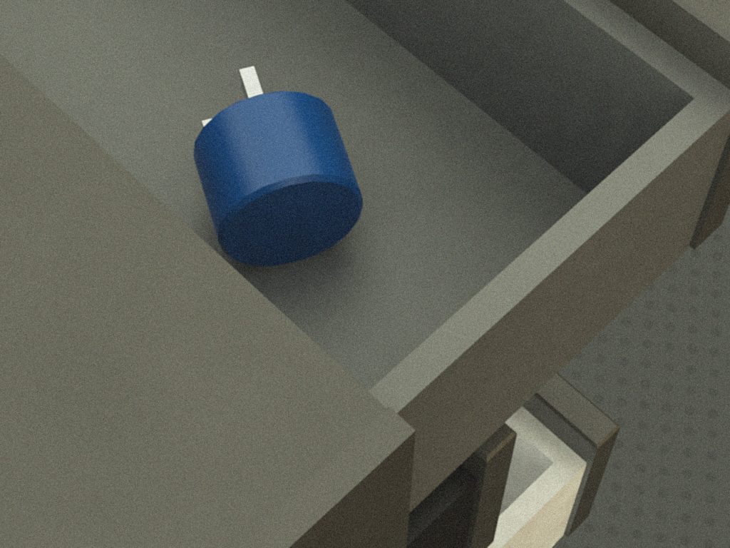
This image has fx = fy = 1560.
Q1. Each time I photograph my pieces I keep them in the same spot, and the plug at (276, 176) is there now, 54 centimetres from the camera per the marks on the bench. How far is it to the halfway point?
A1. 27 centimetres.

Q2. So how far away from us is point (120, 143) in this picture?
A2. 61.4 centimetres.

